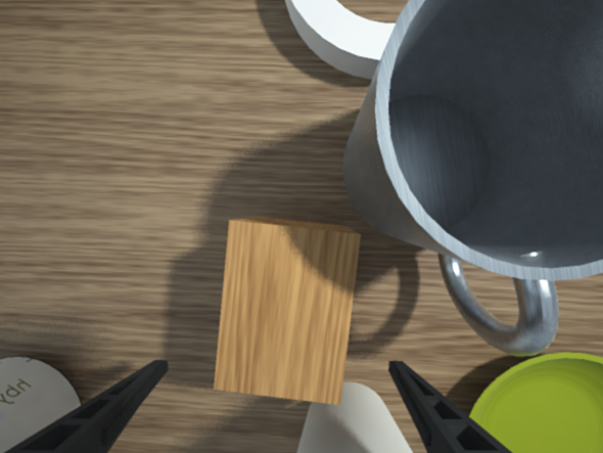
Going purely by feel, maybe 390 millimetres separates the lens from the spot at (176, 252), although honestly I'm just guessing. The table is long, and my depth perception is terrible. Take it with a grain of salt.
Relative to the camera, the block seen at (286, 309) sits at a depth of 123 millimetres.
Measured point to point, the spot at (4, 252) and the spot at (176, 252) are 103 millimetres apart.
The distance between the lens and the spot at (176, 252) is 196 millimetres.
